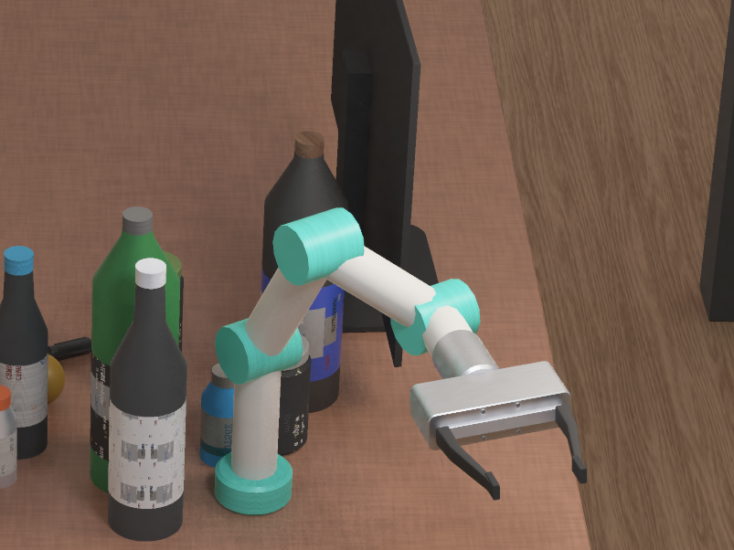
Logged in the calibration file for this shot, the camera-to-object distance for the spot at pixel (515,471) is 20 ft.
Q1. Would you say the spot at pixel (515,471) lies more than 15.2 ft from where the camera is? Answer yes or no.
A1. Yes.

